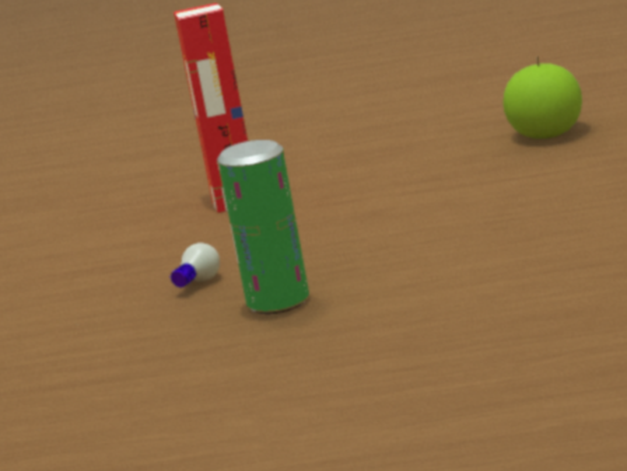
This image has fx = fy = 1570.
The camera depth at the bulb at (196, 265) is 135.5 centimetres.
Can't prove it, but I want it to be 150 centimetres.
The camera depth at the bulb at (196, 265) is 135.5 centimetres.
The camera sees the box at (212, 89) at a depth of 151 centimetres.
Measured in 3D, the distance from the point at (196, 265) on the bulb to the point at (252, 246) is 11.2 centimetres.
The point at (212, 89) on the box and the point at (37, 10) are 134.6 centimetres apart.
